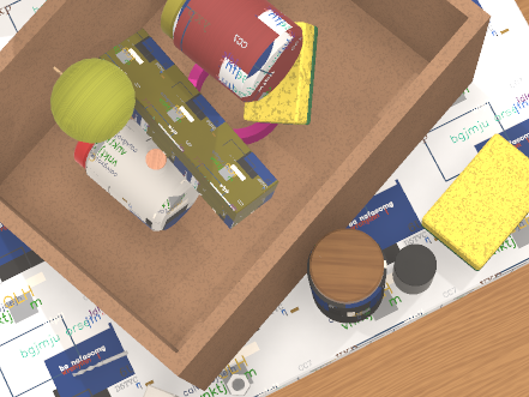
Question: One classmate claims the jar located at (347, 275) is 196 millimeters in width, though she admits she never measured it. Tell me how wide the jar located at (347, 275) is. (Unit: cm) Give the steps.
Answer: Depth ≈ 102.0 cm
Edges: (307, 275), (385, 275)
Size in pixels = 385 − 307 = 78 px
Focal length ≈ 1200 px
Actual size = depth × size in pixels / focal length = 102.0 × 78 / 1200 = 6.6 cm
